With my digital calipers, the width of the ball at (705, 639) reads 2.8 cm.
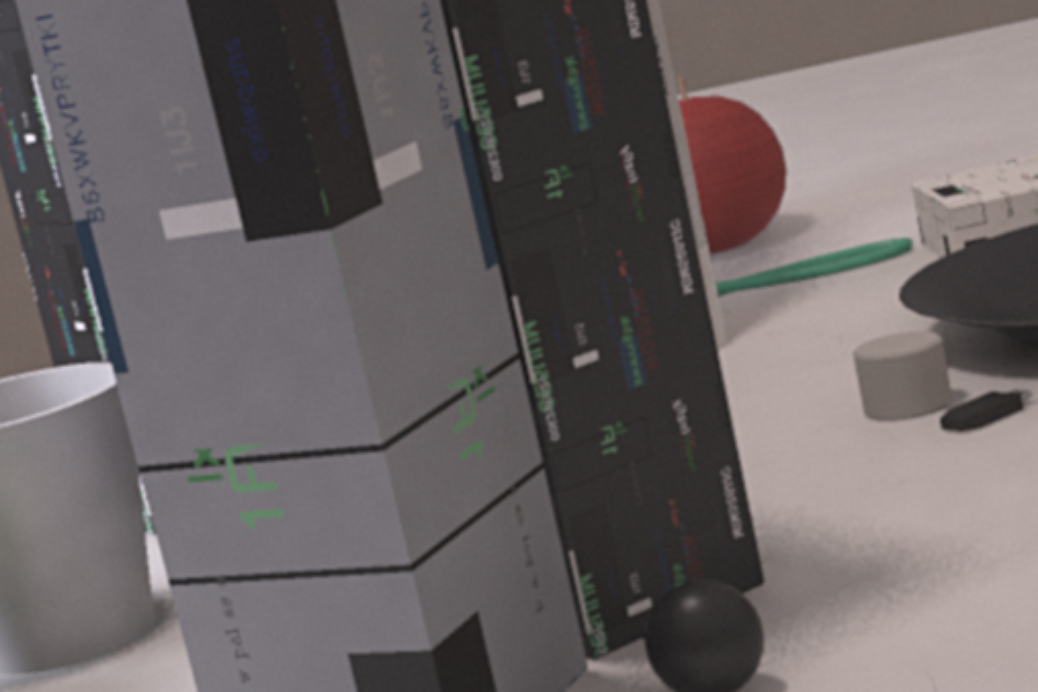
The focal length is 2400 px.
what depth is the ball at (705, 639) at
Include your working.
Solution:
True span = 2.8 cm (your figure)
Opposite edges: (661, 597), (747, 682)
Span in pixels = √((747 − 661)² + (682 − 597)²) = 121 px
Distance from the camera = focal length × true span ÷ span in pixels = 2400 × 2.8 ÷ 121 = 55.5 cm
